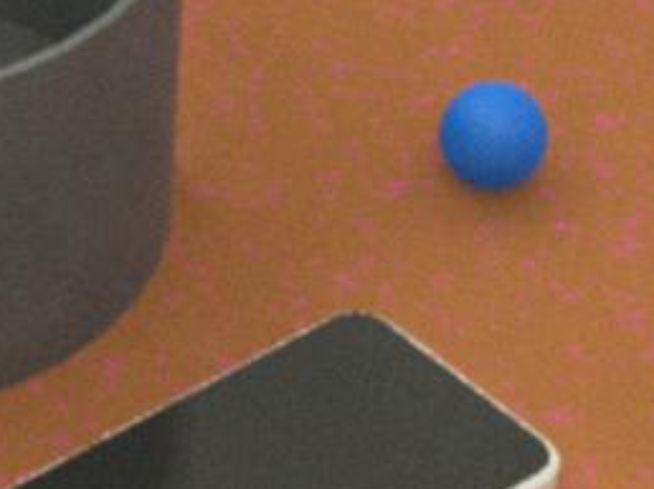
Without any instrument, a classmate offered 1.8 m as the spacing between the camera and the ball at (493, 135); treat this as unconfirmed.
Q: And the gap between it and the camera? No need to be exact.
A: ~1.5 m
